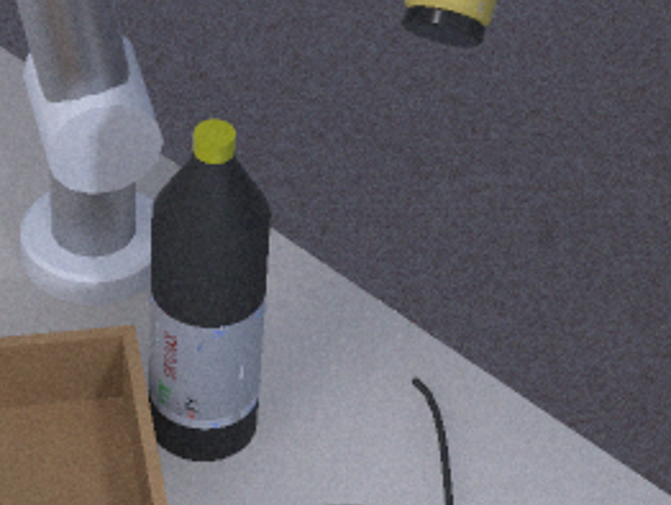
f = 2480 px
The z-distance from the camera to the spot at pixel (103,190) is 200 cm.
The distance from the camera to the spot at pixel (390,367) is 205 cm.
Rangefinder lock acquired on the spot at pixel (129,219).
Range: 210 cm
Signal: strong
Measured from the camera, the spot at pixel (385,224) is 348 cm away.
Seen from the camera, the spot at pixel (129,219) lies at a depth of 210 cm.
